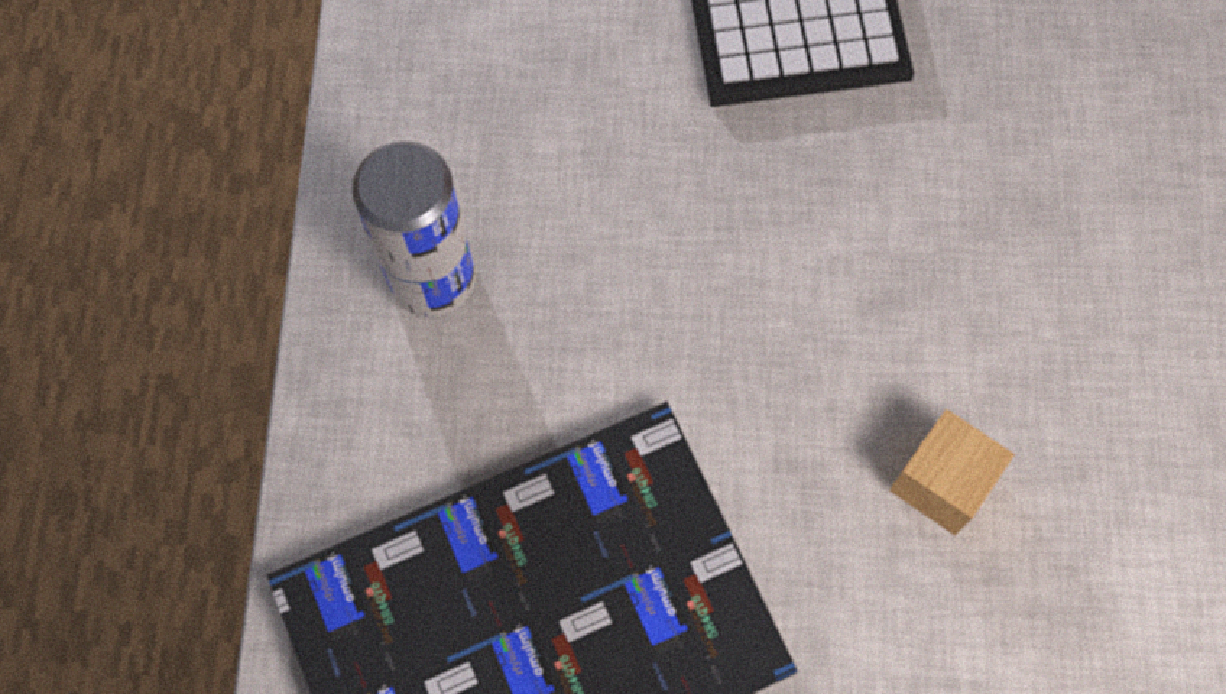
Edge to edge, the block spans 4.4 cm.
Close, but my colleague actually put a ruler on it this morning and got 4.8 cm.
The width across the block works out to 4.8 cm.
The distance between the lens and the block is 87.1 cm.
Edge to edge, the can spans 5.5 cm.
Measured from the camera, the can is 82.5 cm away.
